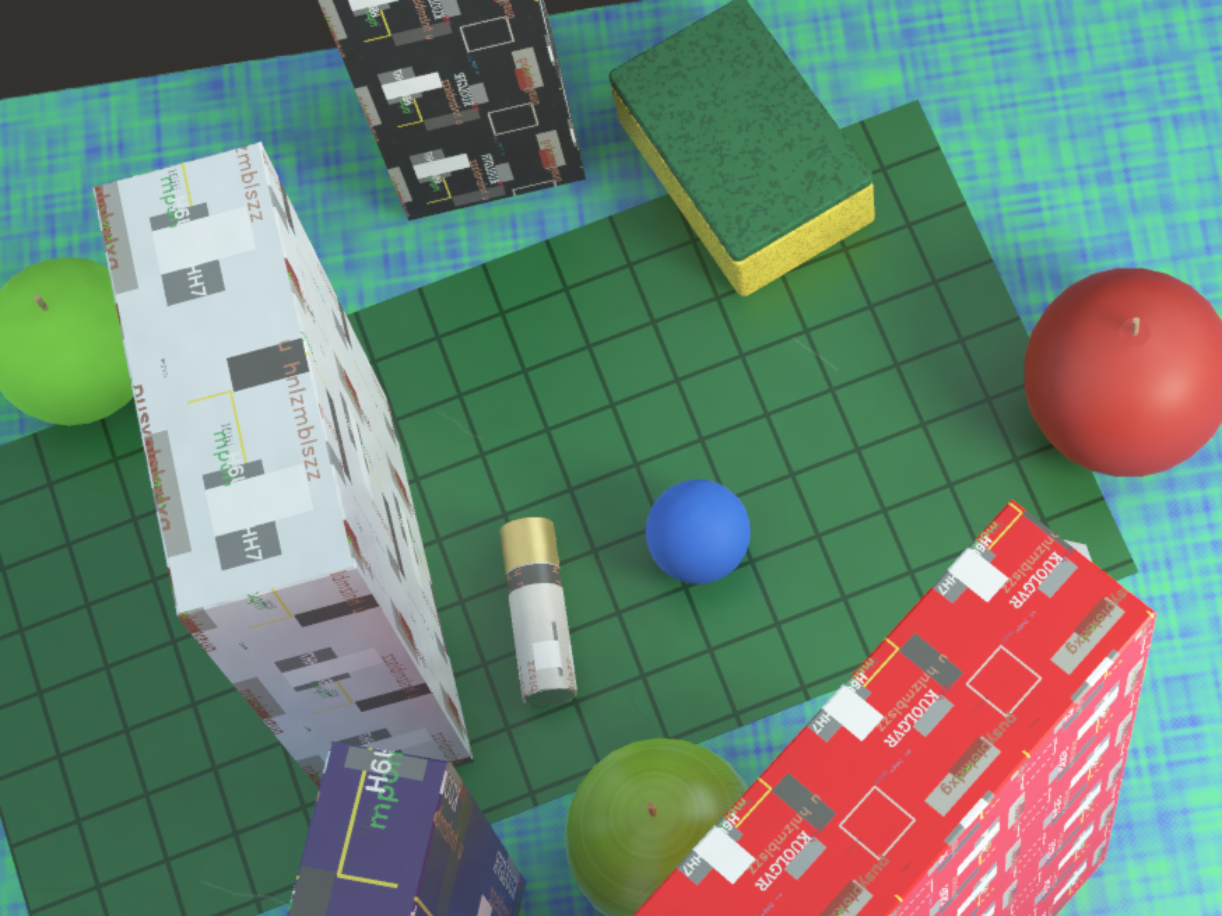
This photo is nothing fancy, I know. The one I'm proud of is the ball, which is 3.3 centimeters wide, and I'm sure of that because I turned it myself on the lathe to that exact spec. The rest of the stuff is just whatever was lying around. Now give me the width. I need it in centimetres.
3.3 centimeters
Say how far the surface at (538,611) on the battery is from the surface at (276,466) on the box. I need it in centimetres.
17.5 centimeters
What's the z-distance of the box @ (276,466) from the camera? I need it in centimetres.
72.5 centimeters
